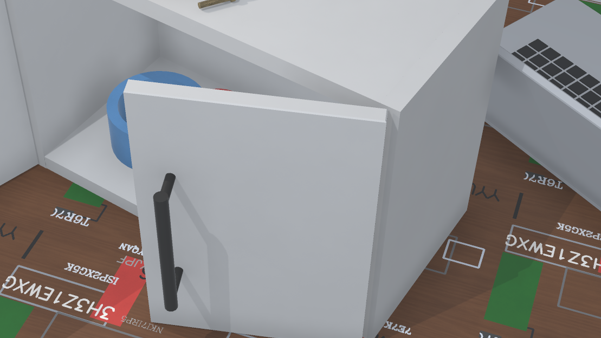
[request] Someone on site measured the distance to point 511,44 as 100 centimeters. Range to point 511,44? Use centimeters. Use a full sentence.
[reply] Relative to the camera, point 511,44 sits at a depth of 100 centimeters.
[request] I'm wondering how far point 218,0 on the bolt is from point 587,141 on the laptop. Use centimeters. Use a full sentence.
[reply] Measured in 3D, the distance from point 587,141 on the laptop to point 218,0 on the bolt is 27.5 centimeters.
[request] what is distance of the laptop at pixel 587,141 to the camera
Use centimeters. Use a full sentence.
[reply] Seen from the camera, the laptop at pixel 587,141 lies at a depth of 75.6 centimeters.
